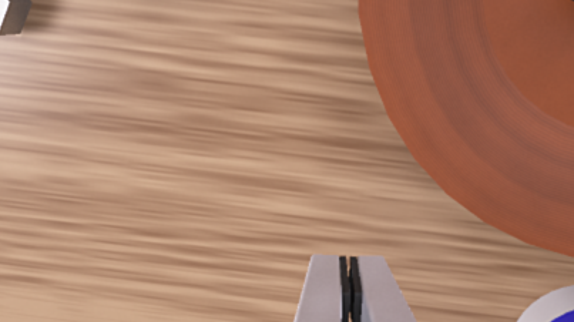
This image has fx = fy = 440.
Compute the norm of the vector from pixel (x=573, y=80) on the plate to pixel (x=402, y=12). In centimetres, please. 7.6 cm
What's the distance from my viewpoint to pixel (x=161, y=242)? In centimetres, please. 21.9 cm
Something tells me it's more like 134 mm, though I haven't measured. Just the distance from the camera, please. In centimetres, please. 21.9 cm
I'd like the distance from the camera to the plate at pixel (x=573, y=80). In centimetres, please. 16.6 cm
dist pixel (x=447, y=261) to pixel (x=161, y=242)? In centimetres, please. 13.7 cm
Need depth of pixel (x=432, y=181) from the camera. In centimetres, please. 19.1 cm
